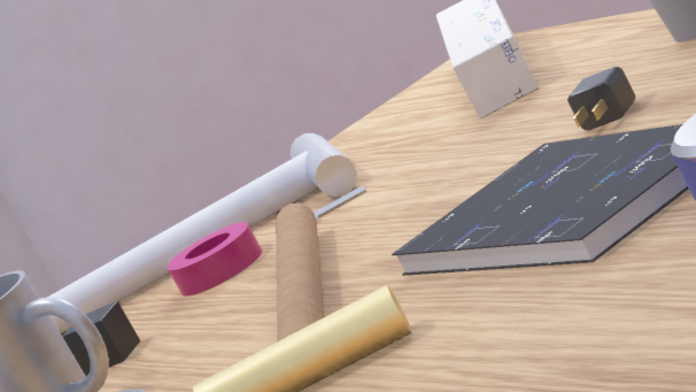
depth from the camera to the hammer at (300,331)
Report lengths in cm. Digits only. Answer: 128
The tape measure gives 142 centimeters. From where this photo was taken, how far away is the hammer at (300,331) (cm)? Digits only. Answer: 142
